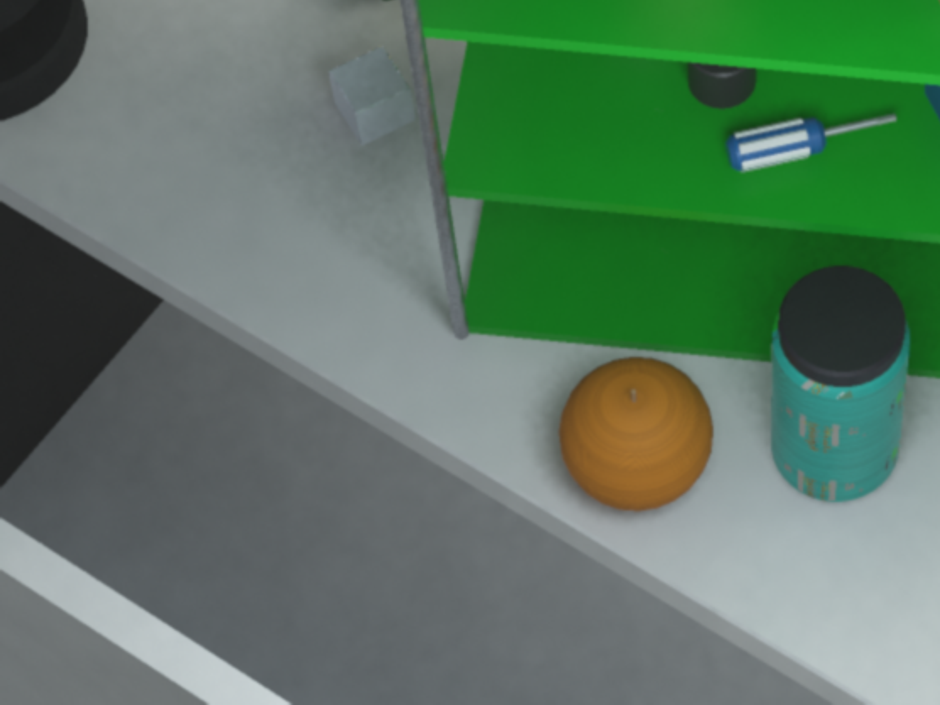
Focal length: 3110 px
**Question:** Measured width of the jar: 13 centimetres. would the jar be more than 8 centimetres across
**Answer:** yes

